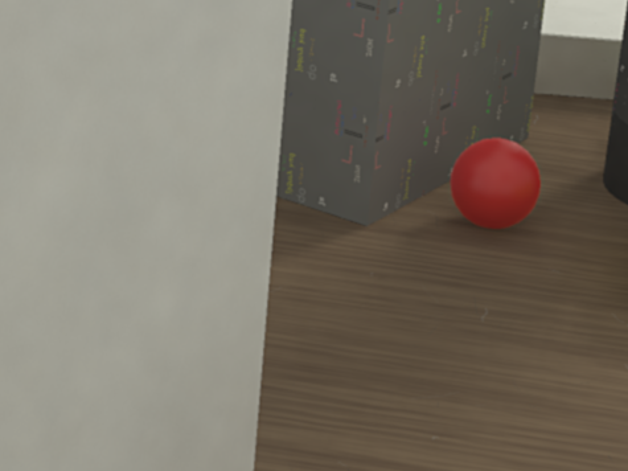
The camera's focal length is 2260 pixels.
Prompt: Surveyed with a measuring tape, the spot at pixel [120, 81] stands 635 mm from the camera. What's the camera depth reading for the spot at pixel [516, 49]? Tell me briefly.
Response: The camera is 1088 mm from the spot at pixel [516, 49].

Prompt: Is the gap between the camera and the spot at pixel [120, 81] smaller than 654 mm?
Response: Yes

